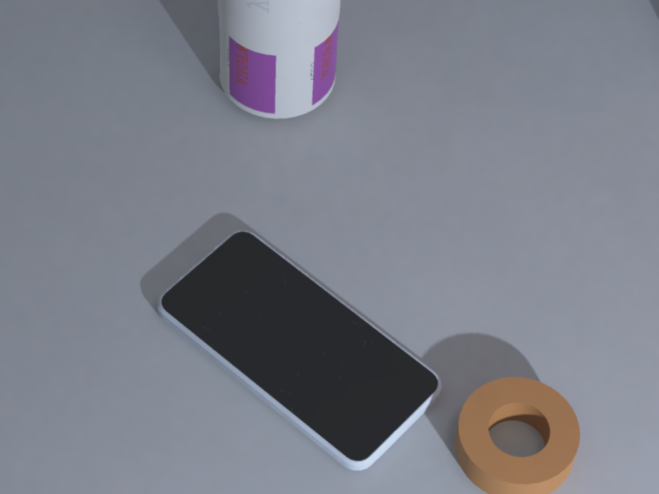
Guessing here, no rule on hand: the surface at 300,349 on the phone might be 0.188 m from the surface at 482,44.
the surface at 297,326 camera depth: 0.986 m
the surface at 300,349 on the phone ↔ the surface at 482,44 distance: 0.251 m
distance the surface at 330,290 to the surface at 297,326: 0.035 m
